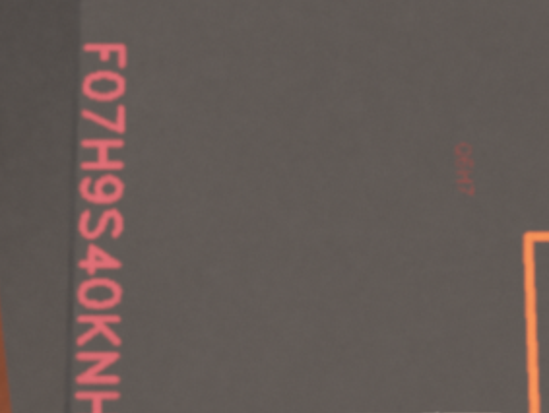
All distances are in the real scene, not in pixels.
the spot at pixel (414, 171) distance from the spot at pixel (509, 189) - 11 millimetres
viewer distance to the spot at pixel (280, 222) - 223 millimetres
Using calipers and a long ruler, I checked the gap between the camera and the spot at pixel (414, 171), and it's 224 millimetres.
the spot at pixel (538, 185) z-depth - 224 millimetres
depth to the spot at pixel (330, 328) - 219 millimetres
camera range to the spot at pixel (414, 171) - 224 millimetres
